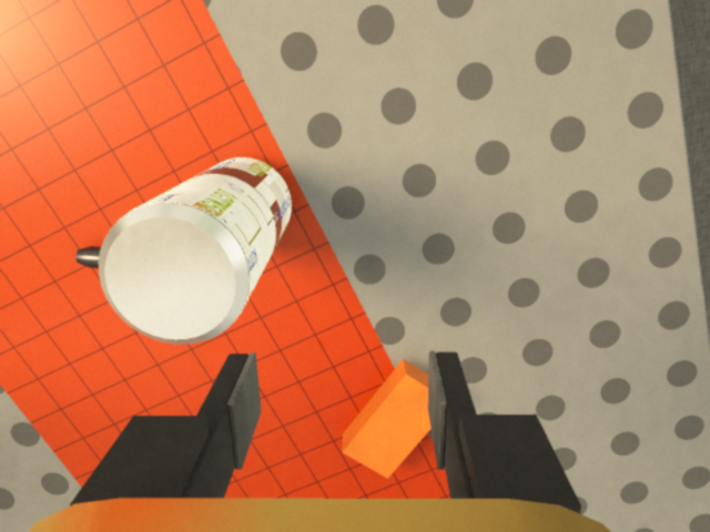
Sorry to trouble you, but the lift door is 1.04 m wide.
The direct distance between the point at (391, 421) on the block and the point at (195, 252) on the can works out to 0.2 m.
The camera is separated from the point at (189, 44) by 0.28 m.
